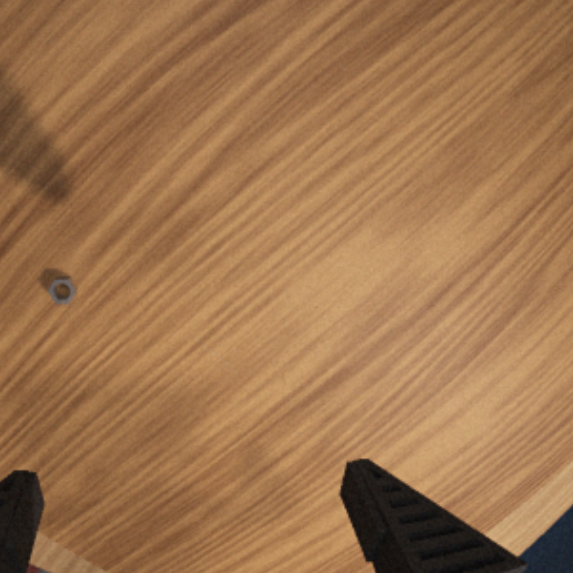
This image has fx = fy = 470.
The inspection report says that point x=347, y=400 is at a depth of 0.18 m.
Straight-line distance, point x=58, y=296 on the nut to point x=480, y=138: 0.156 m.
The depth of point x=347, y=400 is 0.18 m.
